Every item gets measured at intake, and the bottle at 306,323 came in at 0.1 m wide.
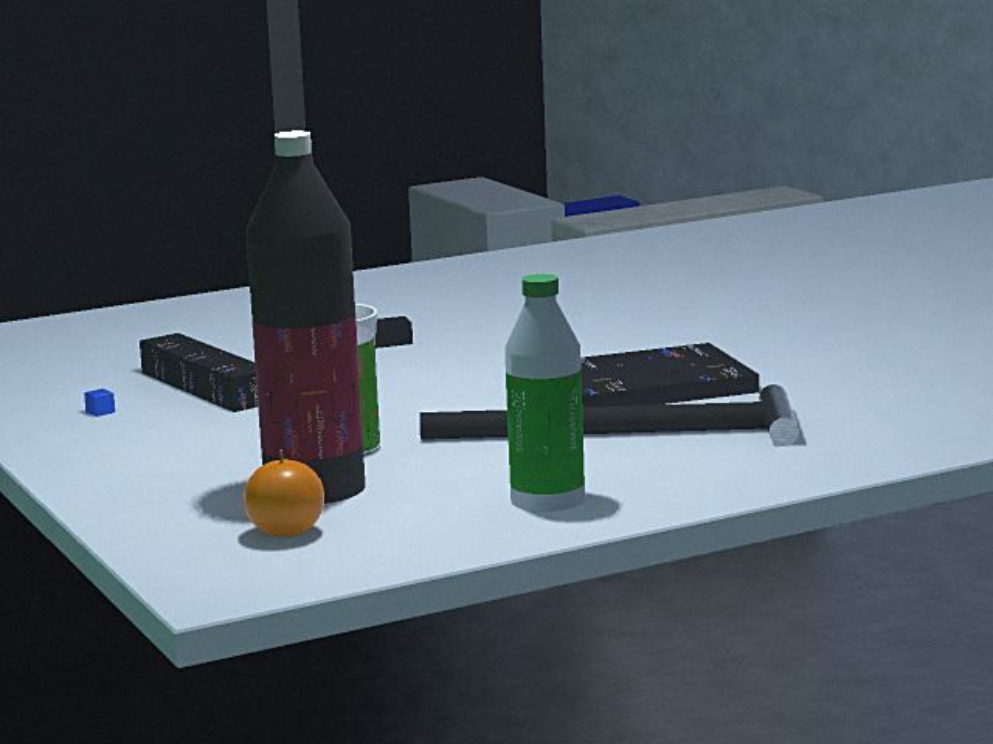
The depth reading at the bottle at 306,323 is 2.27 m.
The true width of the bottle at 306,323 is 0.1 m.
